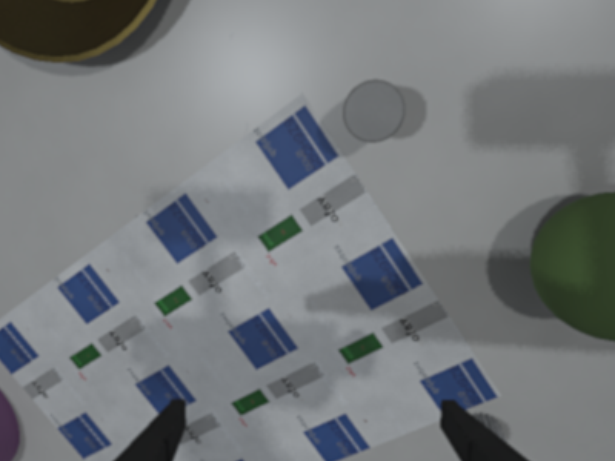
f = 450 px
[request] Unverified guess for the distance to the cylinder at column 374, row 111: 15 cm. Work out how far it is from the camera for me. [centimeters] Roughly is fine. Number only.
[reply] 19
